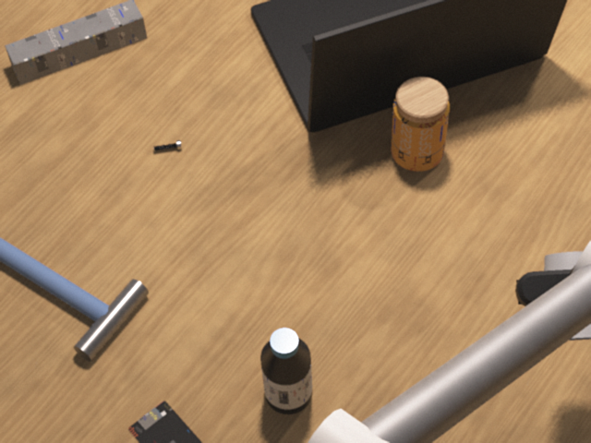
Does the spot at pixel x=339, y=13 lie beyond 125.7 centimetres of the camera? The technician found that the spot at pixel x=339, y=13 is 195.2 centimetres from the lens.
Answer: Yep.
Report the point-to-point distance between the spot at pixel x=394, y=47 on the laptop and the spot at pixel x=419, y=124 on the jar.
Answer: 11.2 centimetres
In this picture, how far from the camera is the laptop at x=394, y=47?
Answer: That's 170.4 centimetres.
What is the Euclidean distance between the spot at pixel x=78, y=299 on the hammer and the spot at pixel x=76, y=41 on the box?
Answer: Straight line: 44.5 centimetres.
